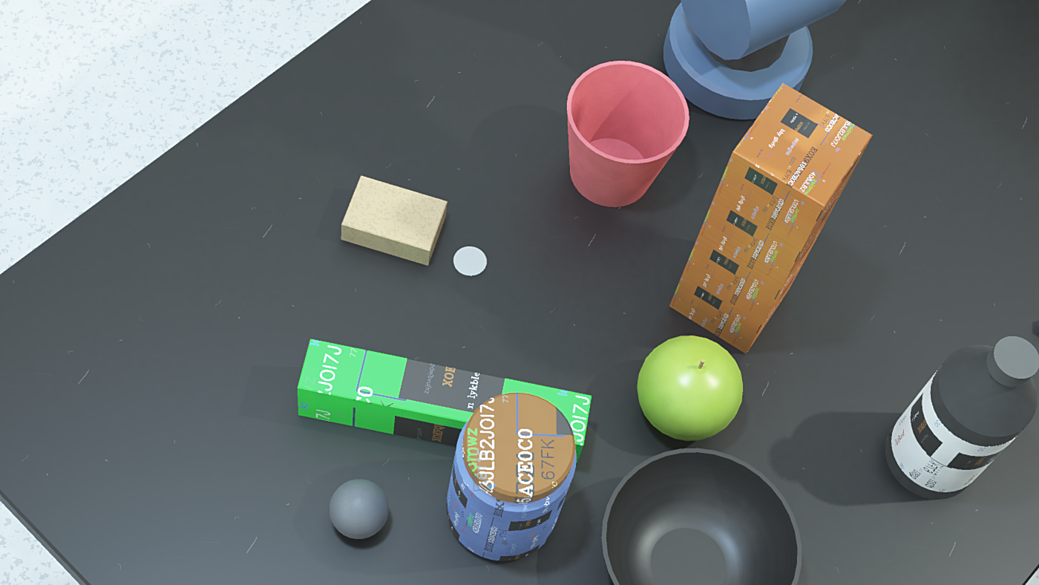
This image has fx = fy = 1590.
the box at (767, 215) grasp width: 7.3 cm
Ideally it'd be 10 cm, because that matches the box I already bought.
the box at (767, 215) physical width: 7.3 cm
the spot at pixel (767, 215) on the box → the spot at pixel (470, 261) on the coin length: 25.2 cm
